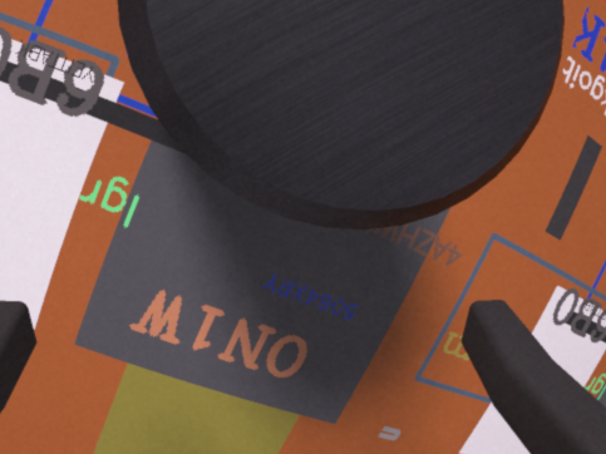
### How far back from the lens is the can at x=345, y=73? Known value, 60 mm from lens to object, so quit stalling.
60 mm

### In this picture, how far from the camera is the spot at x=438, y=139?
65 mm

